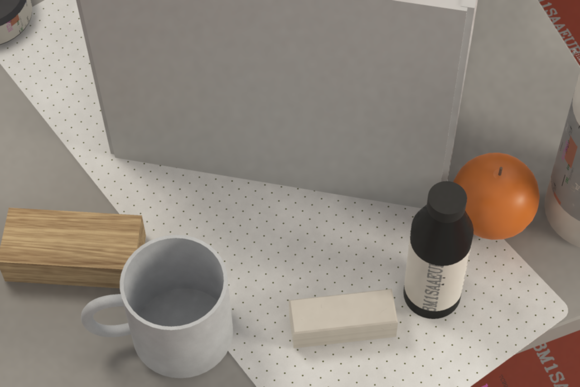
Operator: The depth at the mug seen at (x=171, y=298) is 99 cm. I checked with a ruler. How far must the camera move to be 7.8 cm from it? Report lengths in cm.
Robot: 91.2
